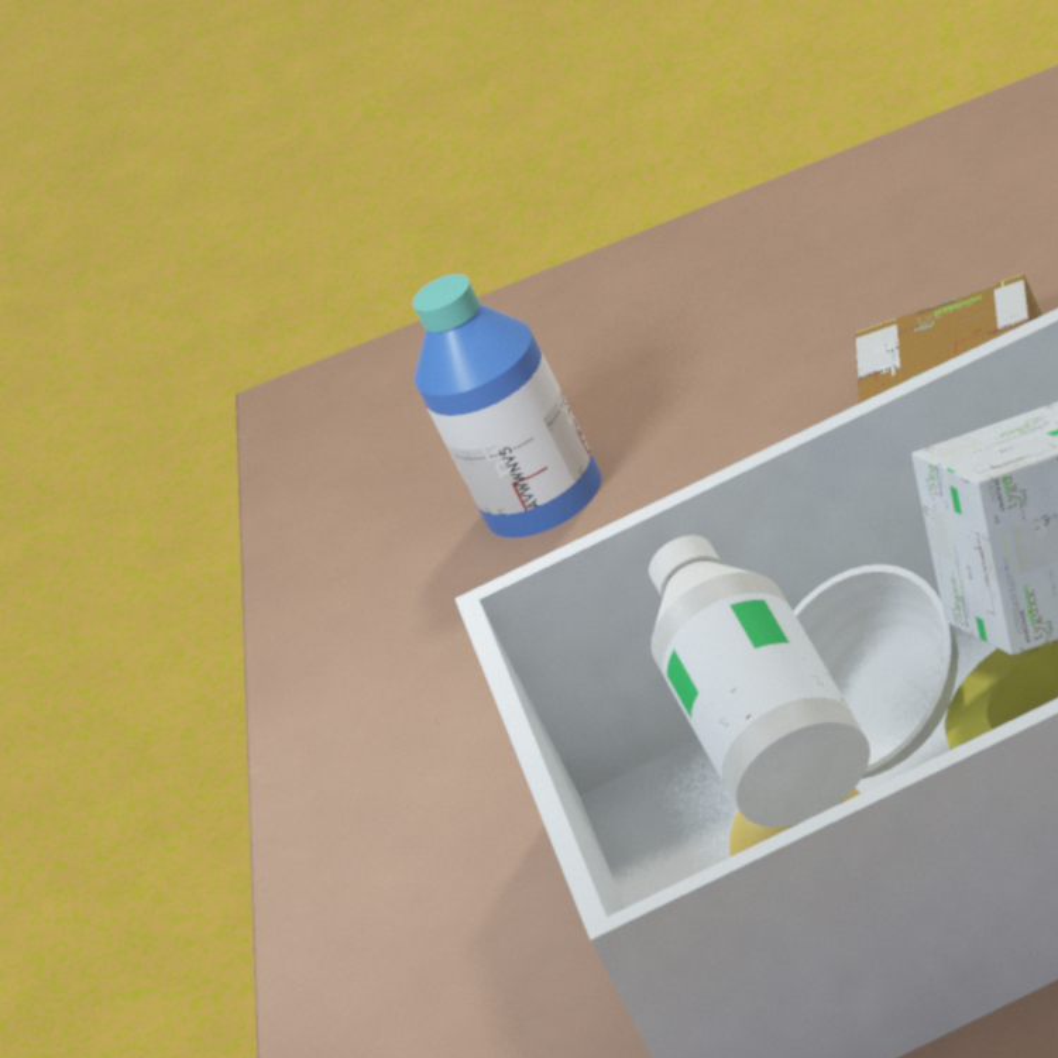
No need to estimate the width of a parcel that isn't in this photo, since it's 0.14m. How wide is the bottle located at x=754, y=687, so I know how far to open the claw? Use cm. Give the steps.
Distance from the camera ≈ 236.8 cm
Endpoints: (684, 713), (809, 642)
Span in pixels = √((809 − 684)² + (713 − 642)²) = 144 px
Focal length ≈ 5580 px
Real span = distance from the camera × span in pixels ÷ focal length = 236.8 × 144 ÷ 5580 = 6.1 cm
